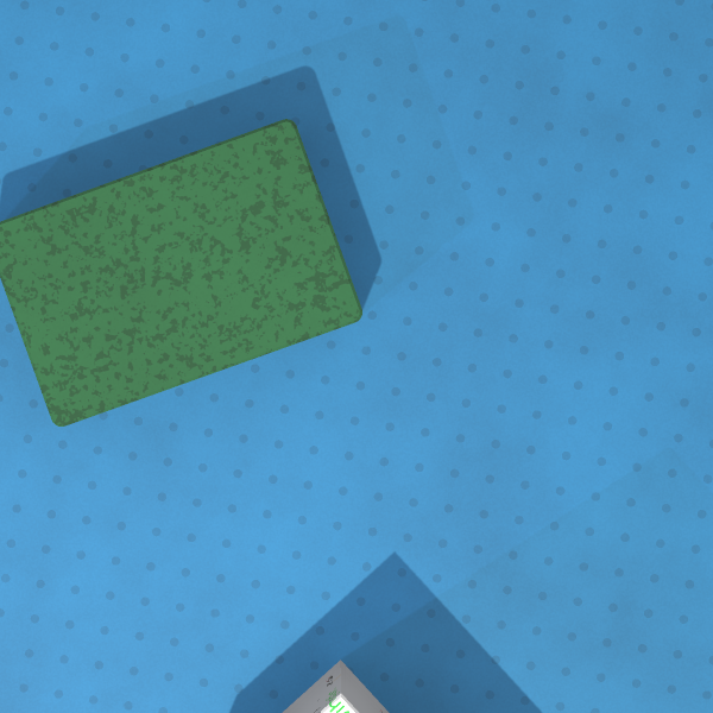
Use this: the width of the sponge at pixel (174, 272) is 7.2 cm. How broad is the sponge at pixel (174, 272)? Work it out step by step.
Physical size ≈ 7.2 cm (from the question)
No estimate is needed, so the answer is 7.2 cm.
